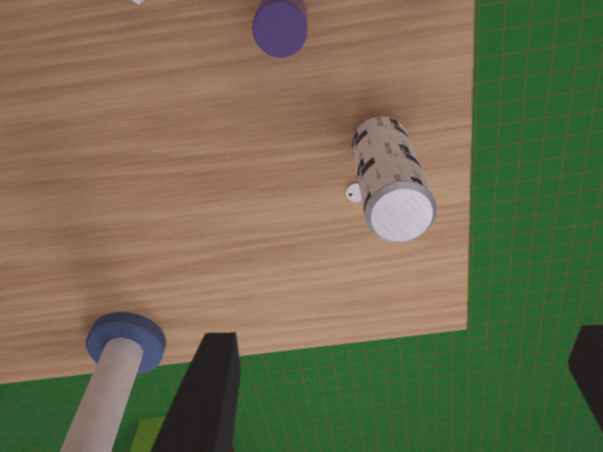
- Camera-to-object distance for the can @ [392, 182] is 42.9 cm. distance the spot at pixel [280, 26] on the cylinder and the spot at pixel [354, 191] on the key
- 22.6 cm
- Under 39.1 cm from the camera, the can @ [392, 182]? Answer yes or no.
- no
